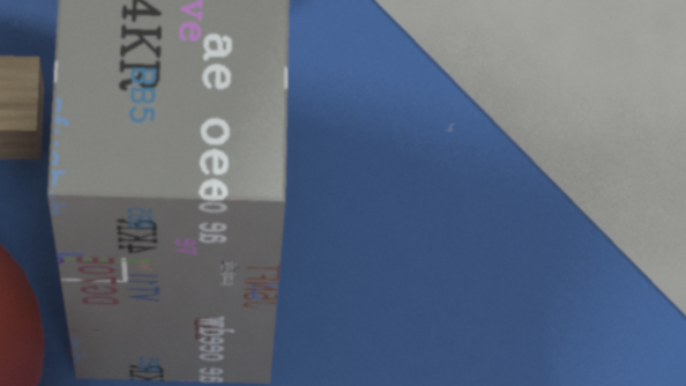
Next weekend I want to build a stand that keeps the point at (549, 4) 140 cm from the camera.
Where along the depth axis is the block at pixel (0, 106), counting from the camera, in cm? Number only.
83.5
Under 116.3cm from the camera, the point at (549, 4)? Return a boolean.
False
